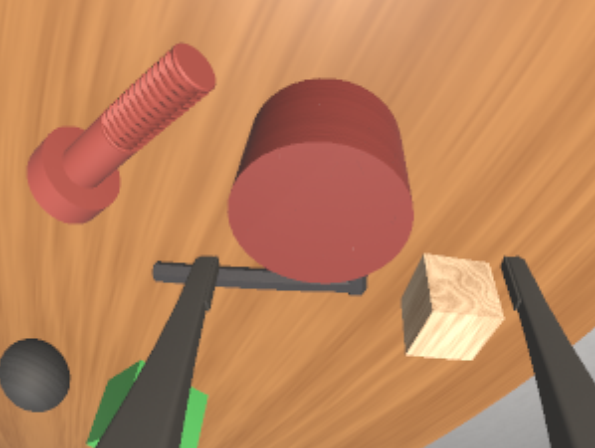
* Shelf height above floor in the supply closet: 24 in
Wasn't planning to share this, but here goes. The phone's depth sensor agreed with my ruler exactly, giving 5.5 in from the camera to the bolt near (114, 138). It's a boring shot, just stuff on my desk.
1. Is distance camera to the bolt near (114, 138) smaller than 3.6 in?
No
